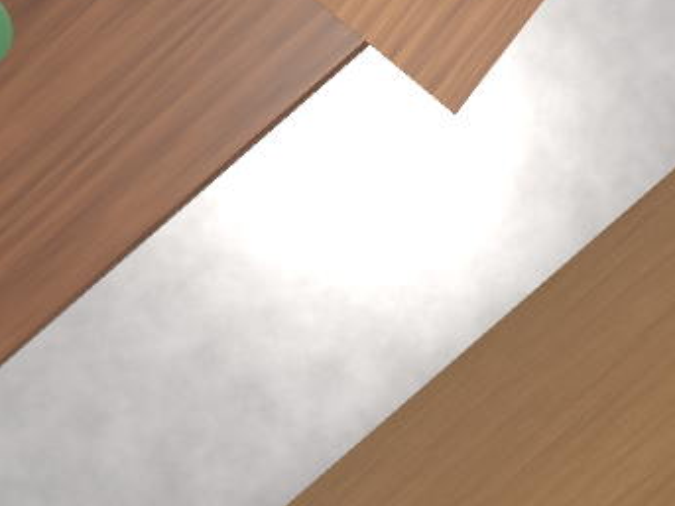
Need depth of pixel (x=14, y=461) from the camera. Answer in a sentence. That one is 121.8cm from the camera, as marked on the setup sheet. Relative to the camera, pixel (x=14, y=461) sits at a depth of 121.8cm.
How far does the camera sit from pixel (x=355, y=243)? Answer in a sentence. The depth of pixel (x=355, y=243) is 122.6cm.
